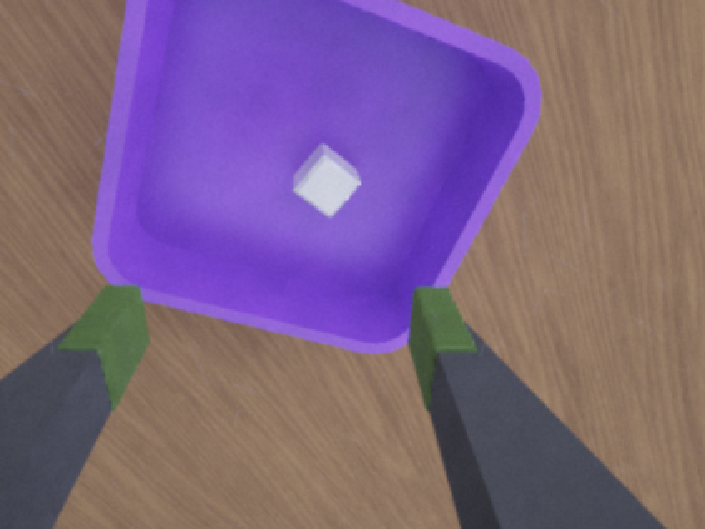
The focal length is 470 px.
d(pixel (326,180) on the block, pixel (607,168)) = 12.7 centimeters
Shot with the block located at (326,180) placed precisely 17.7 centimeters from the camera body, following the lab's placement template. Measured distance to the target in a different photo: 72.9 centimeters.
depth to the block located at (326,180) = 17.7 centimeters
